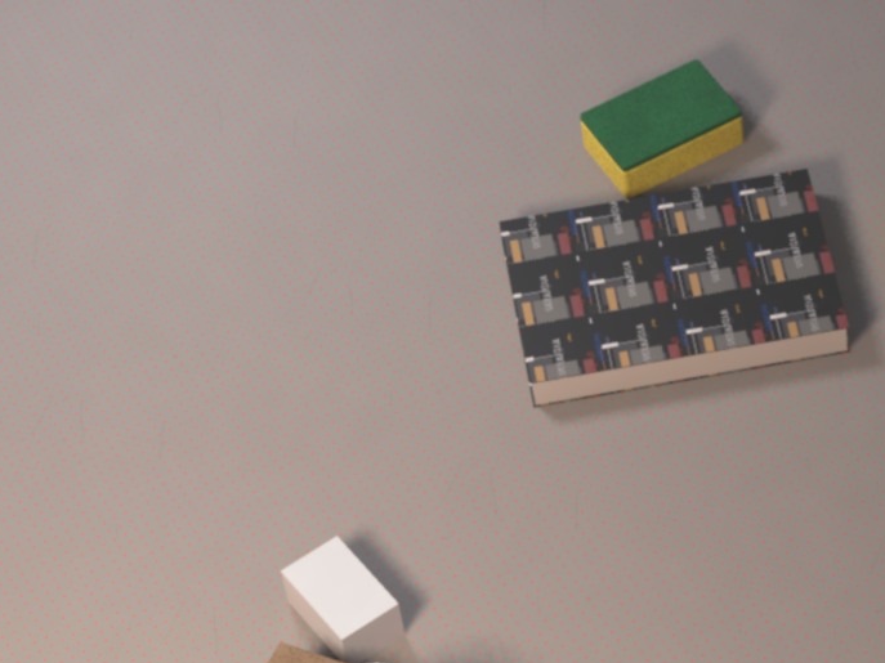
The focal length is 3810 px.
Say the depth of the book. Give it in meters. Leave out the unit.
2.97
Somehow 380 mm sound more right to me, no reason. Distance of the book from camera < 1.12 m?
no
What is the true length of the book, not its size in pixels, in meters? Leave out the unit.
0.25
